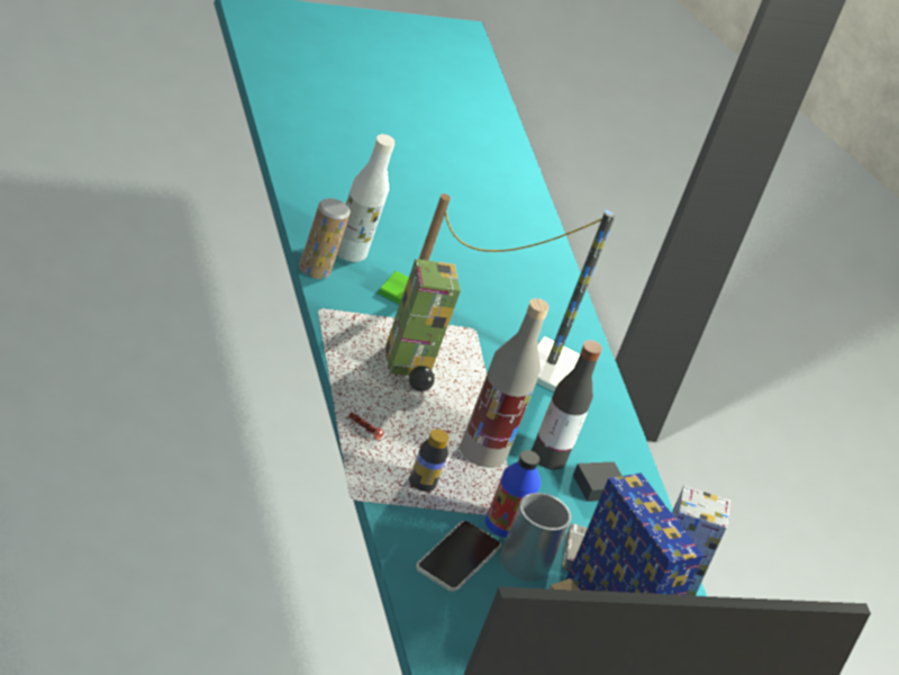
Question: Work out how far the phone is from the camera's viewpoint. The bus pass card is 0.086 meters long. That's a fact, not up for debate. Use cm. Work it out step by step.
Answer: True span ≈ 7.1 cm
Endpoints: (443, 540), (475, 572)
Apparent span = √((475 − 443)² + (572 − 540)²) = 45 px
Focal length ≈ 2990 px
Depth = focal length × true span ÷ apparent span = 2990 × 7.1 ÷ 45 = 471.8 cm
